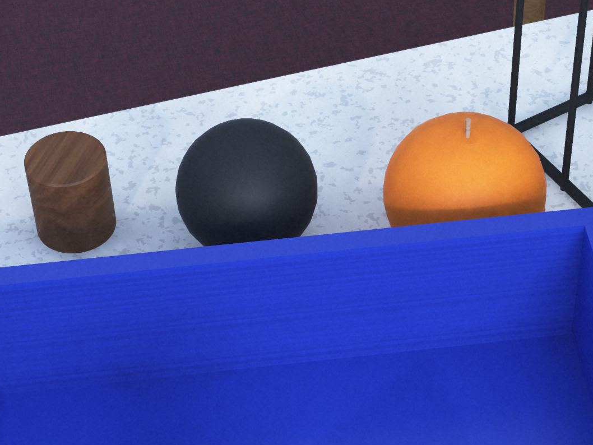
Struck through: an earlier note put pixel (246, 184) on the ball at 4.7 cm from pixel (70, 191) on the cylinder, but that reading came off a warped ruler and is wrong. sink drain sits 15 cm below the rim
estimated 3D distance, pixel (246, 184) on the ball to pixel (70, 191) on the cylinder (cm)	8.9
